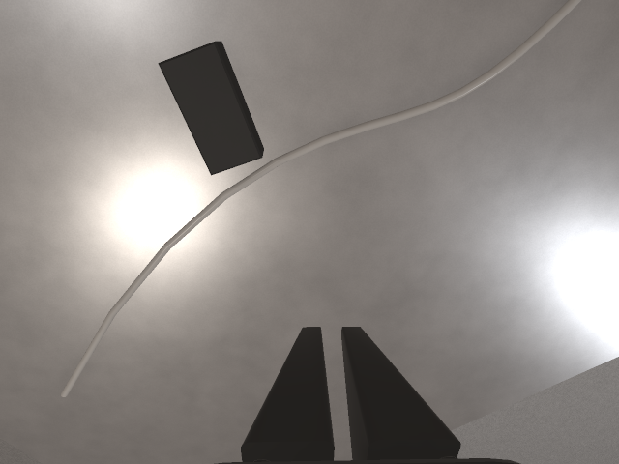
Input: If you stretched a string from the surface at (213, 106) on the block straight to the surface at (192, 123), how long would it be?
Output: 0.6 inches
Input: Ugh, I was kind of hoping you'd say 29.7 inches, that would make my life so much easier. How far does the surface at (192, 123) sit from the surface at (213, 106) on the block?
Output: 0.6 inches
